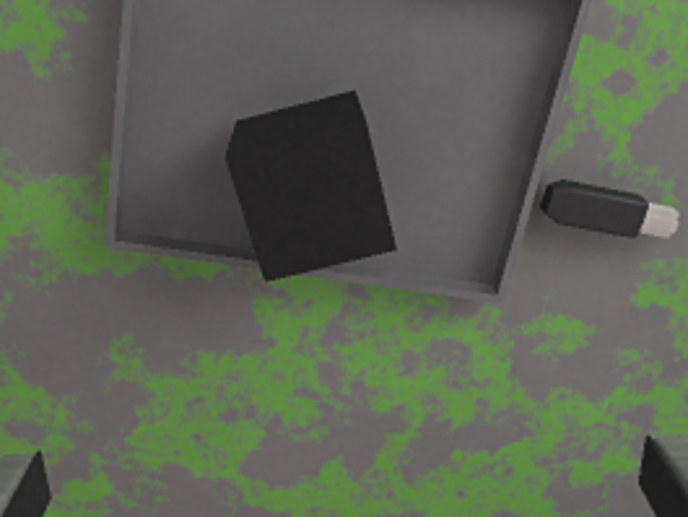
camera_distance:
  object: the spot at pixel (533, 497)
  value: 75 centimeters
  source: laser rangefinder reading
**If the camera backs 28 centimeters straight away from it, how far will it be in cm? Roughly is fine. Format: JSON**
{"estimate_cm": 103}

